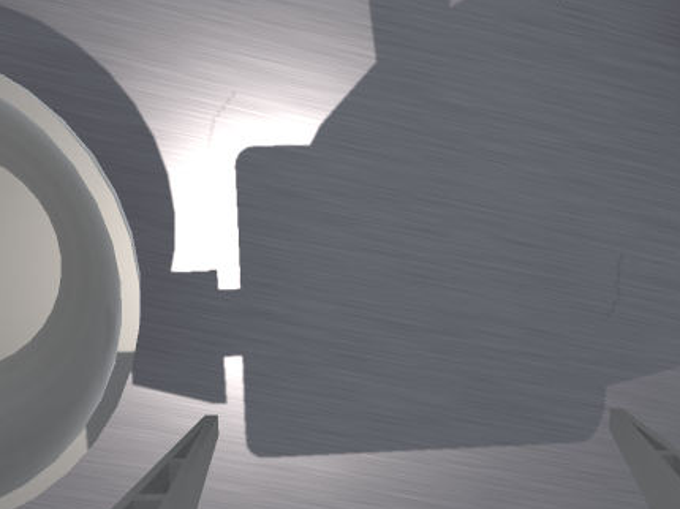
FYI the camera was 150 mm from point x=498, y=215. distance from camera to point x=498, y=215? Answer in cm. 15 cm
